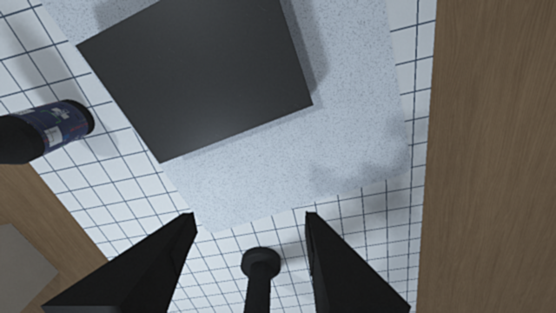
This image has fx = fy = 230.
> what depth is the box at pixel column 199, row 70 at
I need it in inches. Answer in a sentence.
The range from the camera to the box at pixel column 199, row 70 is 11.1in.
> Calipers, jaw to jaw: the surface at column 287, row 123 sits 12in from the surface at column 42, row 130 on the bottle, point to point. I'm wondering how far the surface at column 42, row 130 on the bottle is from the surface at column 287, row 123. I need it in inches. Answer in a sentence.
The distance from the surface at column 42, row 130 on the bottle to the surface at column 287, row 123 is 12in.
